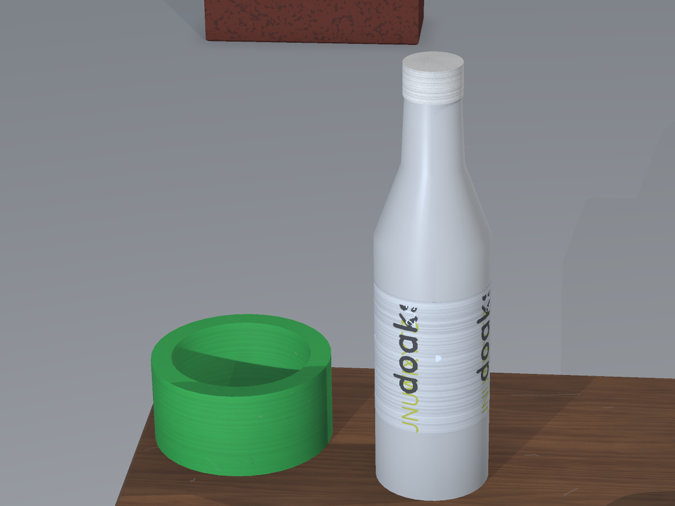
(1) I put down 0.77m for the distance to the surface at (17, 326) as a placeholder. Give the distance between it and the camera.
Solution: 2.87m
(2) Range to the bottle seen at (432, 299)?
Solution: 1.07m
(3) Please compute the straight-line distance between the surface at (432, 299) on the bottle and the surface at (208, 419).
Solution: 0.15m
